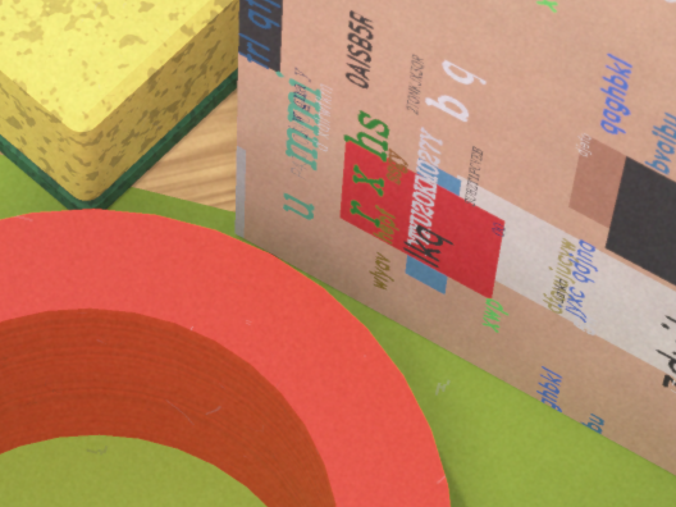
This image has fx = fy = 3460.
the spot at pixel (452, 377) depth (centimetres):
58
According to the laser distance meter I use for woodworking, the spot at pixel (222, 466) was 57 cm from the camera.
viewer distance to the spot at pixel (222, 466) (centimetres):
57
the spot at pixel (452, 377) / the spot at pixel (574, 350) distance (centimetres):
3
